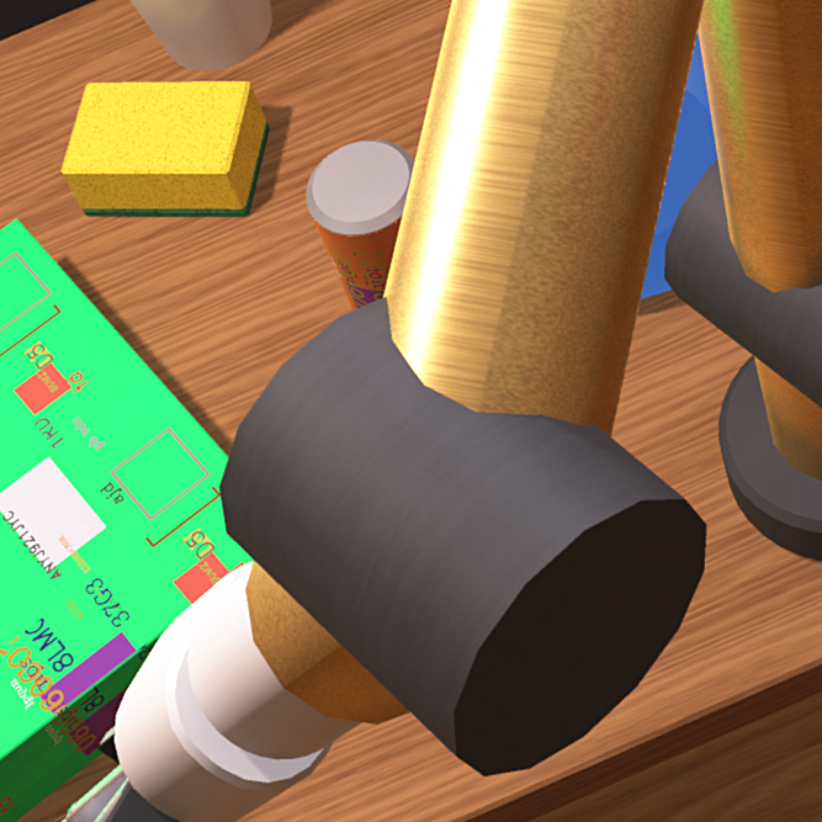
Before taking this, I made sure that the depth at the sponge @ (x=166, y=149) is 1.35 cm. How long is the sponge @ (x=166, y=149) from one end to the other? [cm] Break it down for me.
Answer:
1.35 cm can't be right, so I'll go by the picture.
Distance from the camera: about 135.4 cm
Endpoints: (67, 149), (264, 149)
Size in the image = 264 - 67 = 197 px
Focal length: about 2610 px
True size = distance from the camera * size in the image / focal length = 135.4 * 197 / 2610 = 10.2 cm
